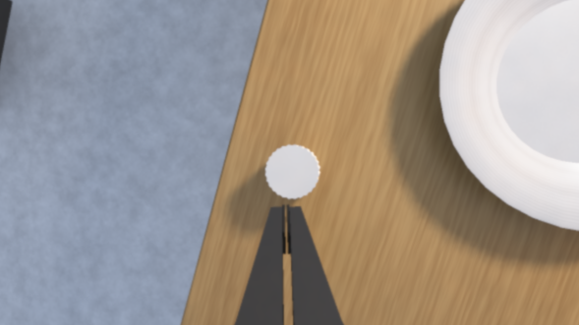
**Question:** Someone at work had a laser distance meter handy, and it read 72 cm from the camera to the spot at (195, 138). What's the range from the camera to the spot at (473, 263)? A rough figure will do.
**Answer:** 13 cm.

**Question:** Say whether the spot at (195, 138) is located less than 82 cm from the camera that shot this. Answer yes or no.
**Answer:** Yes

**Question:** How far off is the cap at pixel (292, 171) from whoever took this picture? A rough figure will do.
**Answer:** It's 12 cm away.

